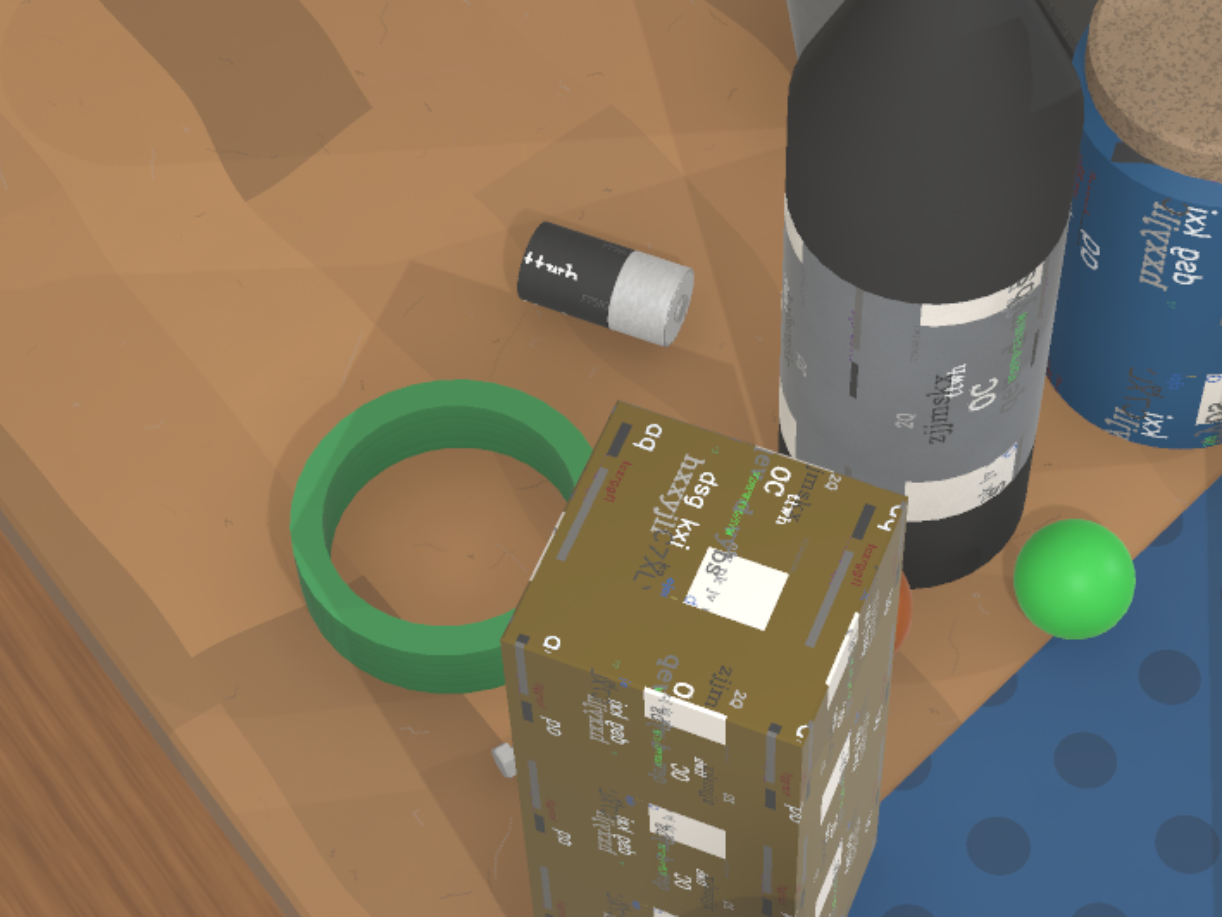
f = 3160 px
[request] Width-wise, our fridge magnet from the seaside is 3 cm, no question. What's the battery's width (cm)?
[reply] 2.5 cm
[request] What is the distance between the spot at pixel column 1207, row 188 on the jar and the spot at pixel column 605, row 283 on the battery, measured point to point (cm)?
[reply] 20.5 cm
